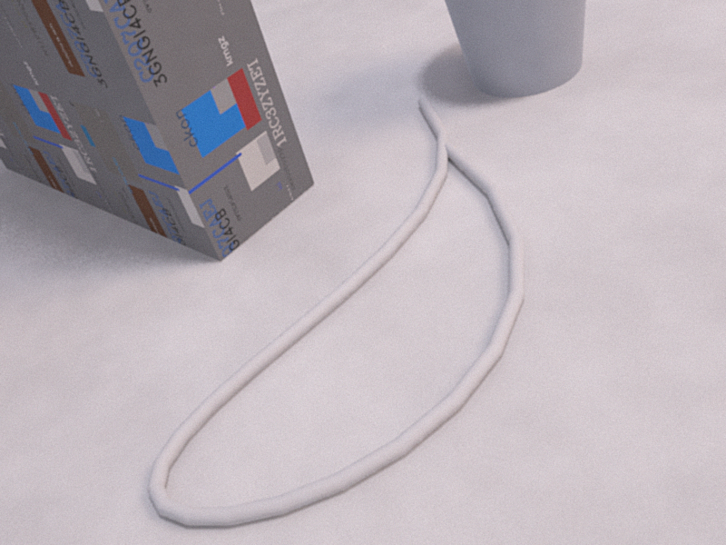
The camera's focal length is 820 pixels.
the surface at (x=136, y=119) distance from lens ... 11.6 in
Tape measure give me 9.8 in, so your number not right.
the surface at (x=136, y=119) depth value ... 9.8 in
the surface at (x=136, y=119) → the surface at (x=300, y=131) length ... 3.7 in
